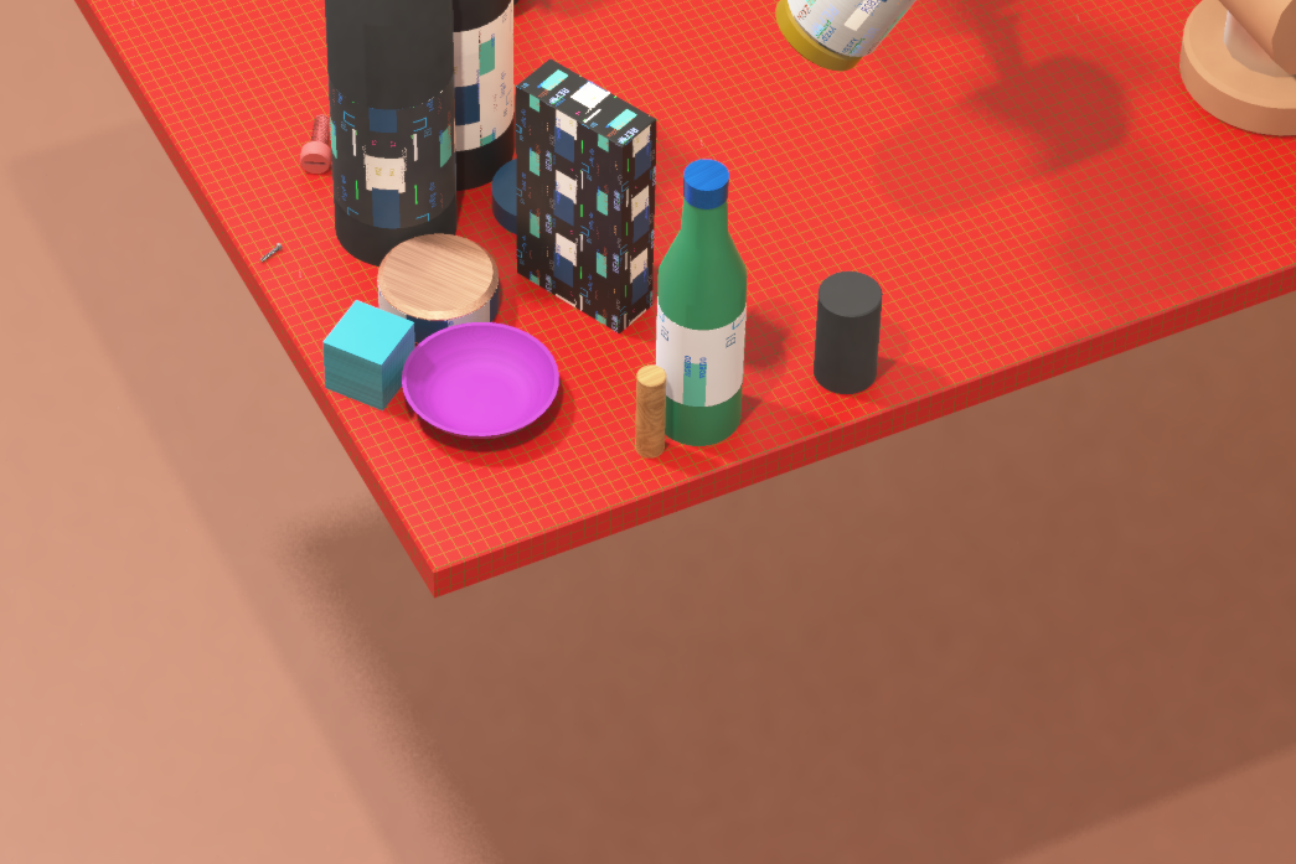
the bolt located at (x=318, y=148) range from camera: 3.29 m
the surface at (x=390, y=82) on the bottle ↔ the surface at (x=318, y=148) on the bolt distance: 0.2 m
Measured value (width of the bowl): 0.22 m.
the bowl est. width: 0.22 m
